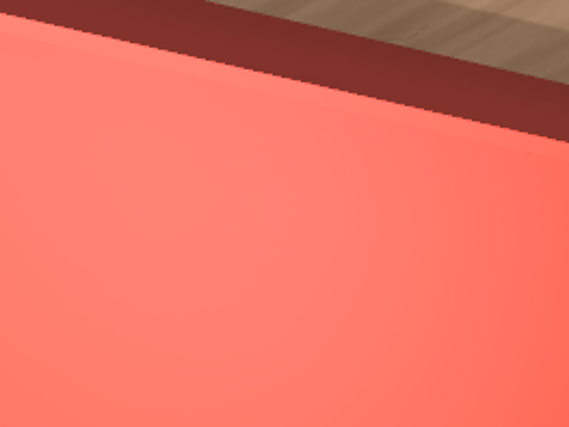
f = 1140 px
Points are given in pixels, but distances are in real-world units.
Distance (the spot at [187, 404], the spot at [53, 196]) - 7 centimeters
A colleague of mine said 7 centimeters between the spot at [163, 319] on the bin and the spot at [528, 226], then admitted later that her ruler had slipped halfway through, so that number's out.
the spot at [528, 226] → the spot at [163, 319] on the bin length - 10 centimeters
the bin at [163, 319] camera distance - 32 centimeters
